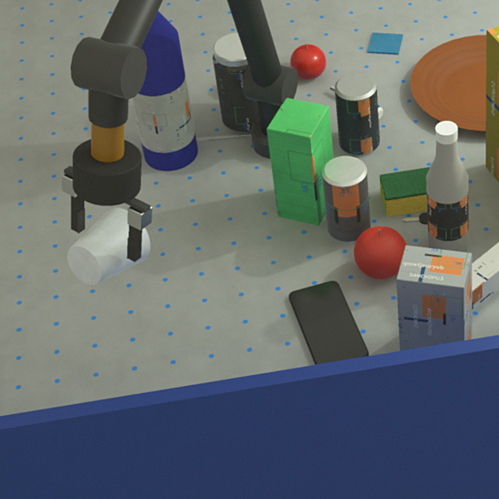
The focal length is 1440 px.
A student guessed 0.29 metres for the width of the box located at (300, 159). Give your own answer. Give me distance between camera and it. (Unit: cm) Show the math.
Actual span ≈ 9.4 cm
Edge pixels: (271, 164), (331, 159)
Span in pixels = sqrt((331 - 271)^2 + (164 - 159)^2) = 60 px
Distance = focal length * actual span / span in pixels = 1440 * 9.4 / 60 = 225.6 cm
